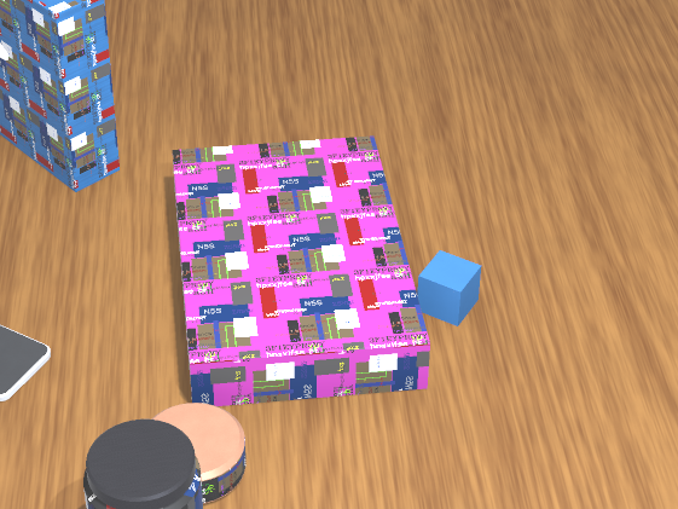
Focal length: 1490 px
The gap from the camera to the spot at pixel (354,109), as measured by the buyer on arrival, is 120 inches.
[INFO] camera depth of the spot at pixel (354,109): 120 inches
